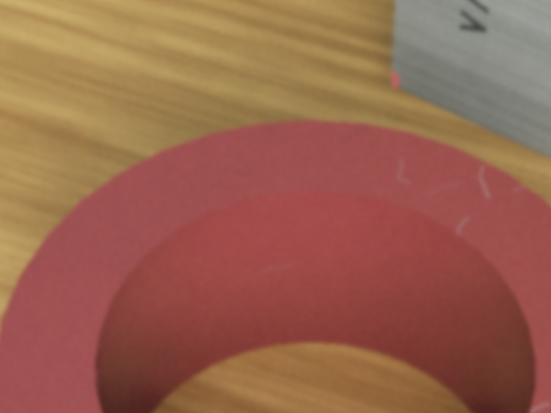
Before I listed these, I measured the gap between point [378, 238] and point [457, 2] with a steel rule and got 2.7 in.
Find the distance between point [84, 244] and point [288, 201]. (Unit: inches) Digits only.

1.6

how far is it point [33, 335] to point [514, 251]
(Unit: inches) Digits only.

3.5

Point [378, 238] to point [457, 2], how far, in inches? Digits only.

2.7

